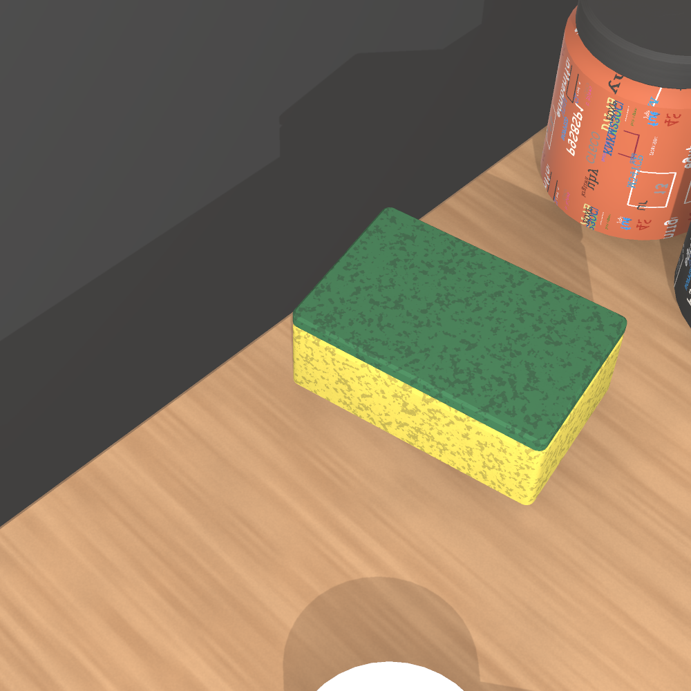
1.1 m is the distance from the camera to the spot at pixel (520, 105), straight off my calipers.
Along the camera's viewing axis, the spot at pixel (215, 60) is 0.79 m out.
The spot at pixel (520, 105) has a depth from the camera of 1.1 m.
